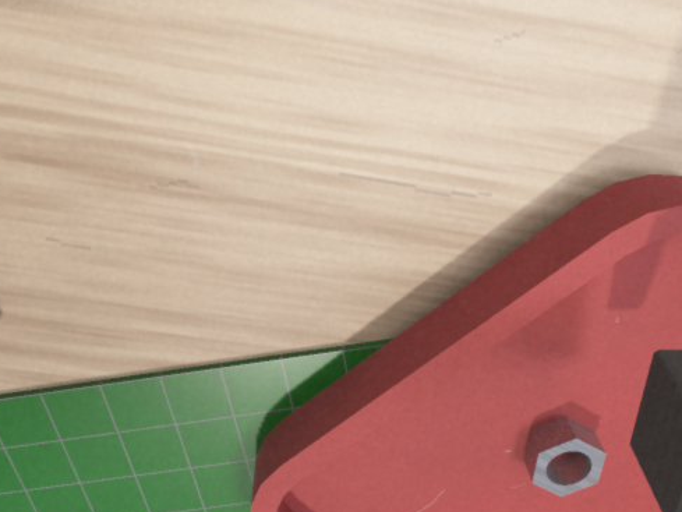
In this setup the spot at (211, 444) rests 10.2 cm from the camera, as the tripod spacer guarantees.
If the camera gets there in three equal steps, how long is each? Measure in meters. 0.034
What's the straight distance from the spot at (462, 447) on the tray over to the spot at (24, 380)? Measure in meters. 0.063
